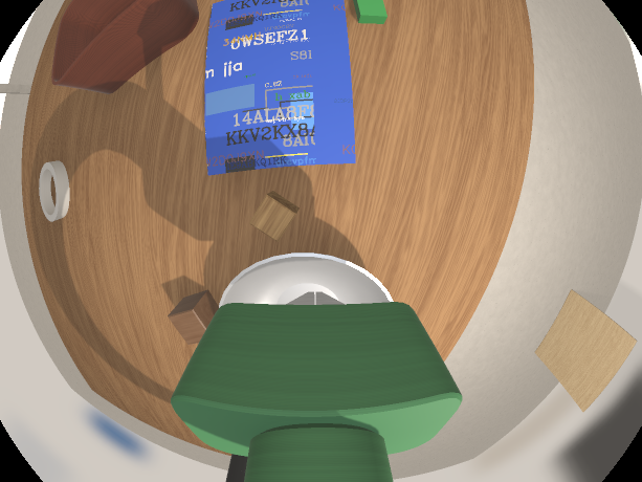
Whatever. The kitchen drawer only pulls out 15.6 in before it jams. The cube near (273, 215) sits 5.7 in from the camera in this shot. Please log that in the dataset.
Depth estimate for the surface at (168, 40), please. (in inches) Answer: Roughly 4.2 in
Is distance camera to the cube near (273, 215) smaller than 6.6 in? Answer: Yep
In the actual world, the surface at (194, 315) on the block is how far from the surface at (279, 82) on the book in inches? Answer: Roughly 7.2 in
